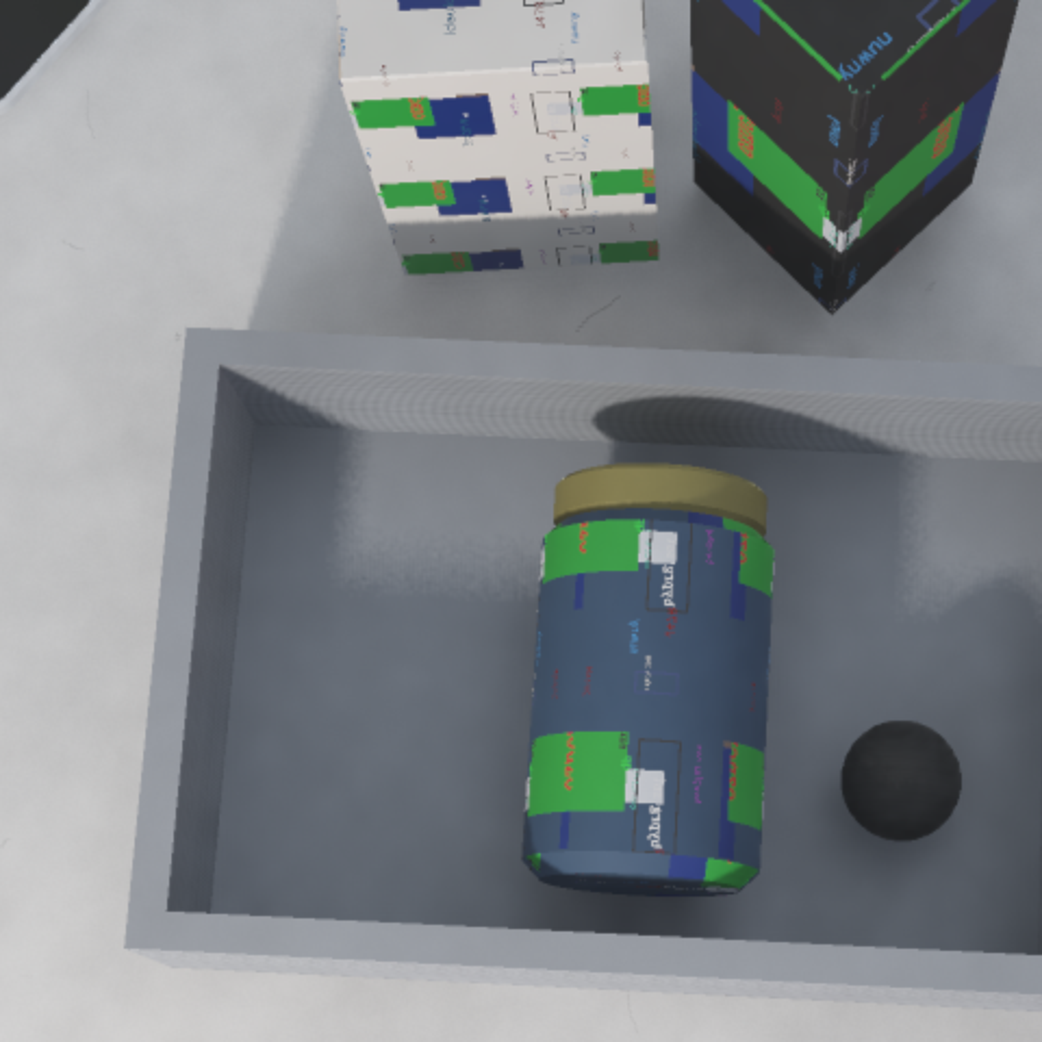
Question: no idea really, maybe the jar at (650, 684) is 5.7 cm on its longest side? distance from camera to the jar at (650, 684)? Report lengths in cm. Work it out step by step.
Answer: Real size: about 13.9 cm
Endpoints: (638, 895), (665, 466)
Size in pixels = sqrt((665 - 638)^2 + (895 - 466)^2) = 430 px
Focal length: about 2700 px
Distance from the camera = focal length * real size / size in pixels = 2700 * 13.9 / 430 = 87.3 cm
